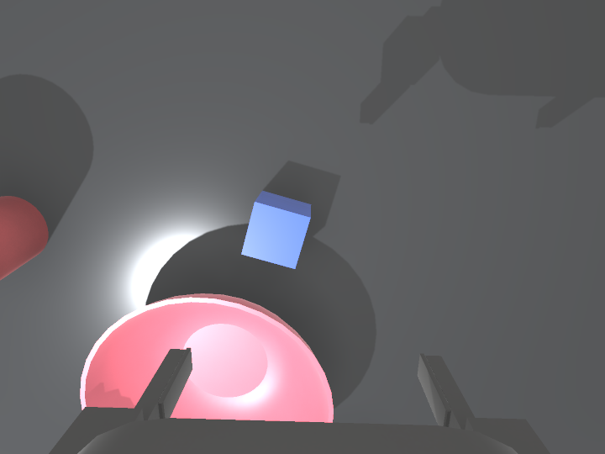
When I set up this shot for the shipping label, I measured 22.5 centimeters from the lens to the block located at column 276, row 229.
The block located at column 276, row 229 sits 22.5 centimeters from the camera.
